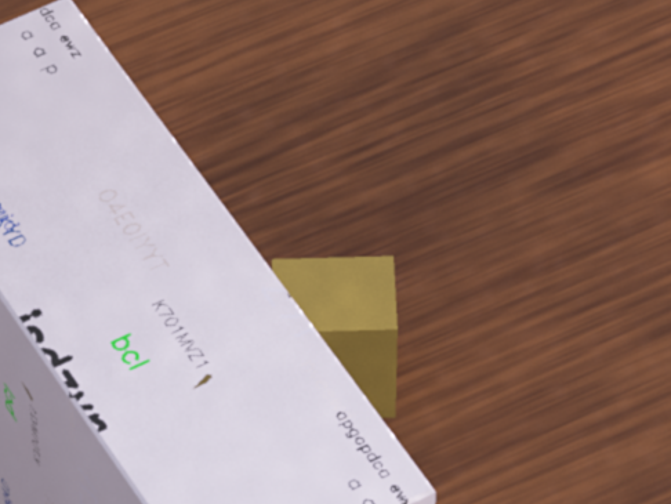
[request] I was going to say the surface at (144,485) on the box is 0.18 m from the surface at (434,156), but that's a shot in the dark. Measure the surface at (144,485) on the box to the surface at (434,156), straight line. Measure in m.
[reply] 0.336 m
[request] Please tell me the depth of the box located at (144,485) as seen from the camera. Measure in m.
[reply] 1.022 m
